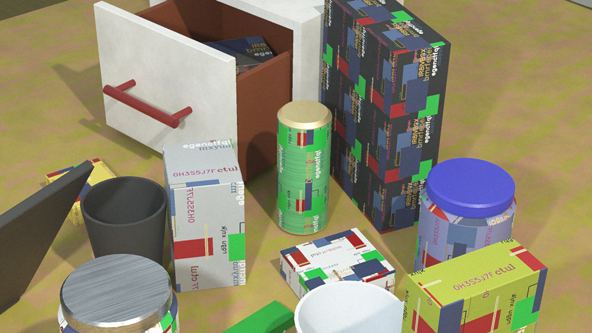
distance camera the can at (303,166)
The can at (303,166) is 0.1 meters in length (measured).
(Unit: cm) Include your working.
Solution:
Physical span = 10.0 cm, as given
Endpoints: (303, 235), (304, 100)
Apparent span = √((304 − 303)² + (235 − 100)²) = 135 px
Focal length ≈ 960 px
Distance = focal length × physical span ÷ apparent span = 960 × 10.0 ÷ 135 = 71.1 cm
